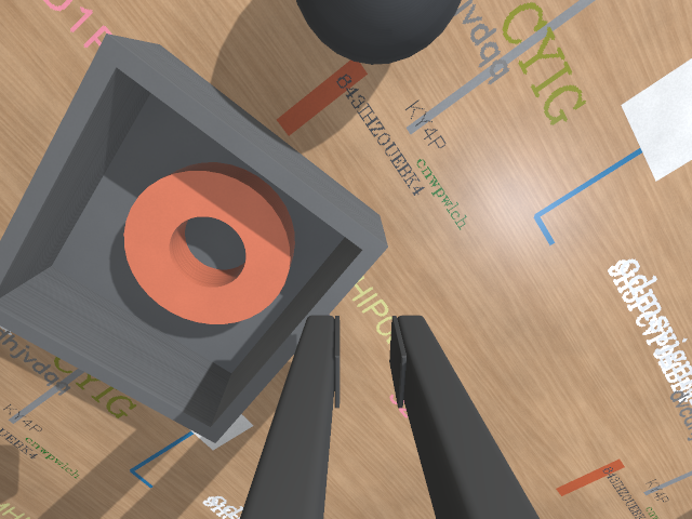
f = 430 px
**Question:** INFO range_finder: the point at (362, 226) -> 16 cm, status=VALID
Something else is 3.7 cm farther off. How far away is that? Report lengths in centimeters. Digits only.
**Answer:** 19.7

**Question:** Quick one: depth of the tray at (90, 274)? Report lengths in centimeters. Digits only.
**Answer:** 20.8

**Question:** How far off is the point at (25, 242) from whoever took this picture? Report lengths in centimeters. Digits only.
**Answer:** 16.3

